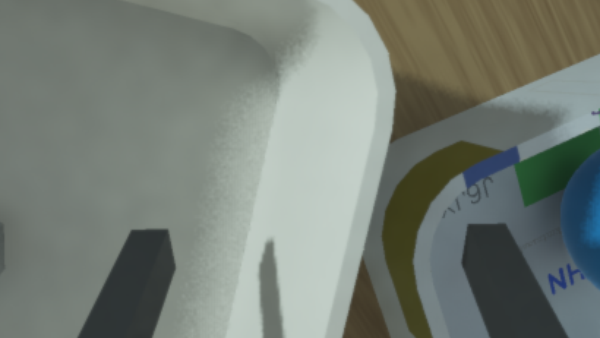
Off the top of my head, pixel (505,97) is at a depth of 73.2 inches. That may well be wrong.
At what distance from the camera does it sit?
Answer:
Pixel (505,97) sits about 7.6 inches away.
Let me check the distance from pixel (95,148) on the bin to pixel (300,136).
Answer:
About 2.8 inches.
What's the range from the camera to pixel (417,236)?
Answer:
I'd estimate 5.6 inches.
